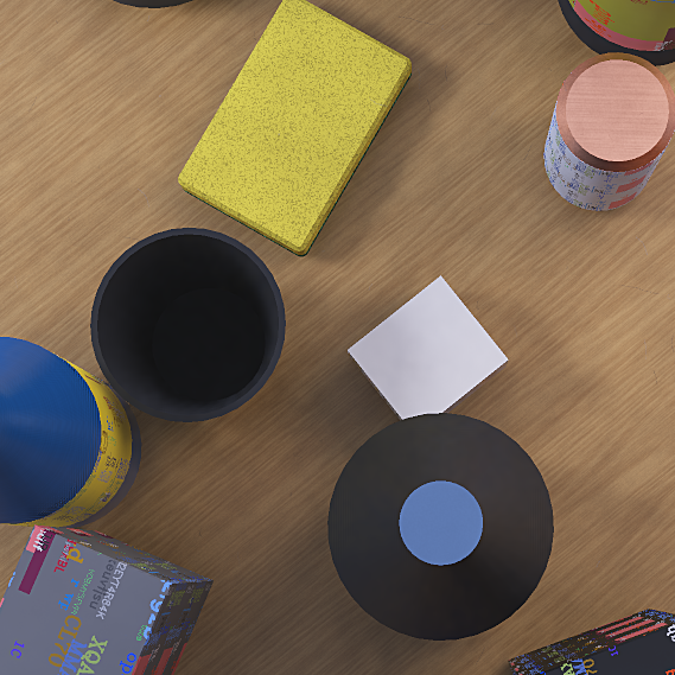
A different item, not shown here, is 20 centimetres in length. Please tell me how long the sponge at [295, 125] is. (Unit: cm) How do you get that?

Depth: about 123.4 cm
Endpoints: (239, 221), (352, 28)
Size in the image = sqrt((352 - 239)^2 + (221 - 28)^2) = 224 px
Focal length: about 2580 px
True size = depth * size in the image / focal length = 123.4 * 224 / 2580 = 10.7 cm
